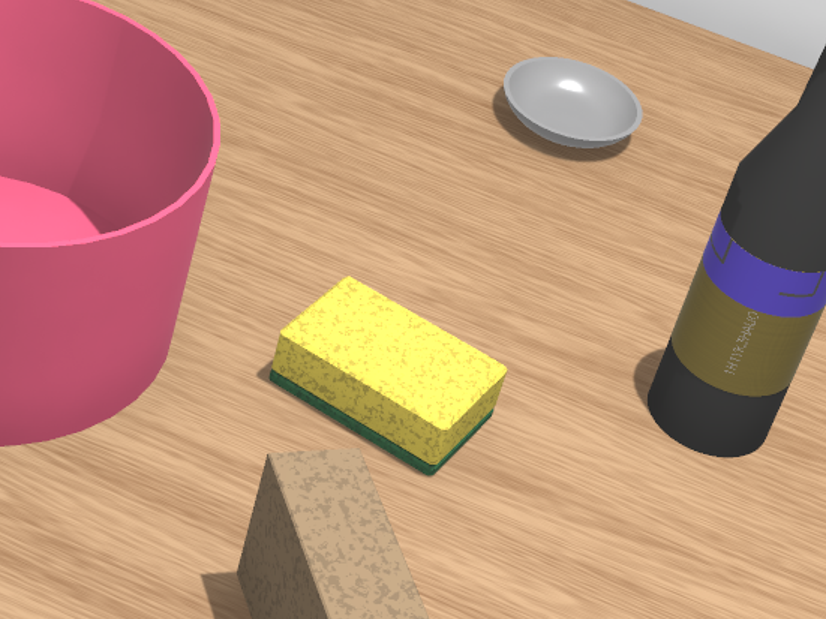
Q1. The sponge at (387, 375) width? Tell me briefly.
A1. Around 0.064 meters across.

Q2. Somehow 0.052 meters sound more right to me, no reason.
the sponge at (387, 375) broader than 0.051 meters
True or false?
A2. true

